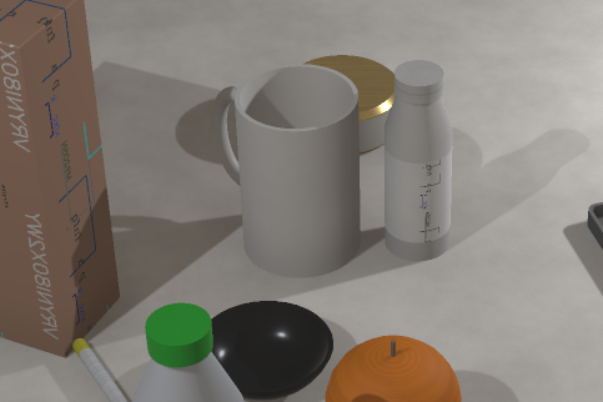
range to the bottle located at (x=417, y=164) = 105.9 cm.
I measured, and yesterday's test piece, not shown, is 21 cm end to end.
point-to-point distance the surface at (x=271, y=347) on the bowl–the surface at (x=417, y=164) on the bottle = 14.3 cm.
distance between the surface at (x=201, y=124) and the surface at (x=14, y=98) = 31.4 cm.
